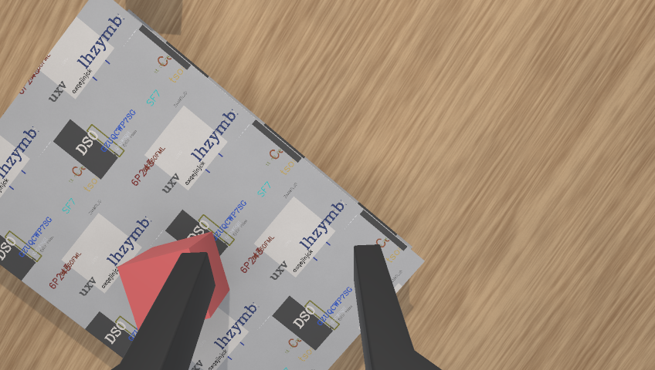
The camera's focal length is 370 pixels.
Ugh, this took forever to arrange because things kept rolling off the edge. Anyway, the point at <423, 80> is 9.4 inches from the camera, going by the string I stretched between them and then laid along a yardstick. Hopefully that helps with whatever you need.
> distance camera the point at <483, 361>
approx. 10.1 inches
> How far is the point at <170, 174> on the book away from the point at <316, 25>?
approx. 5.1 inches
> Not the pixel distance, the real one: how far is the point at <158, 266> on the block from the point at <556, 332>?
approx. 10.3 inches
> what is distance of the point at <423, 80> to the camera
9.4 inches
